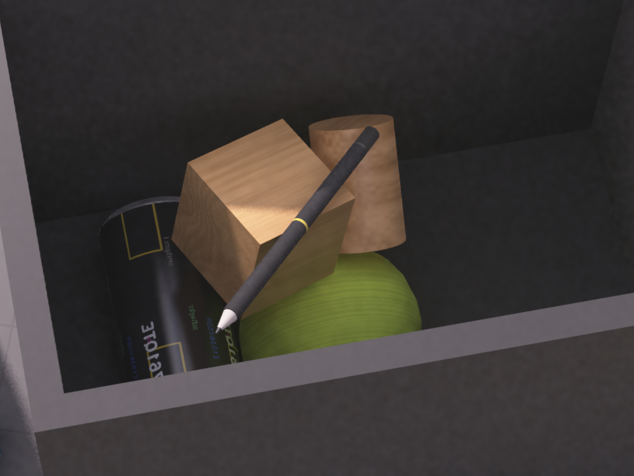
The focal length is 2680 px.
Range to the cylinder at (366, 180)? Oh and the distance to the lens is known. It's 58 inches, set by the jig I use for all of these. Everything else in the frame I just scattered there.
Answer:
58 inches
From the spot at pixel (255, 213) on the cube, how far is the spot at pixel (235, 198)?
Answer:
0.6 inches
